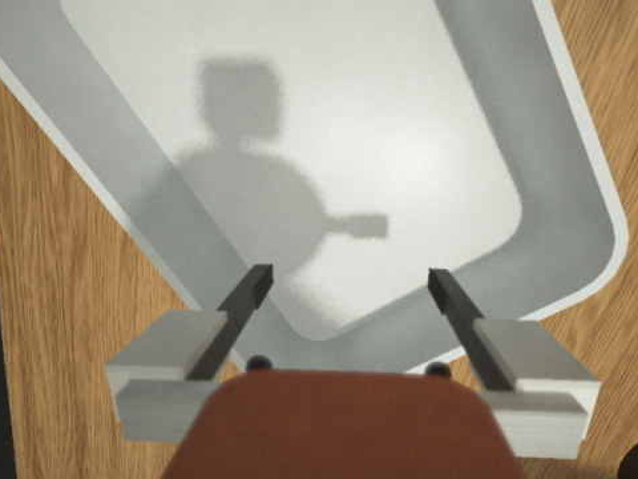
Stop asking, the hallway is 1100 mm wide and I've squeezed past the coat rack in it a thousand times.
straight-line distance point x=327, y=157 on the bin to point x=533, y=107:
112 mm
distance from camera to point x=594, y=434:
246 mm
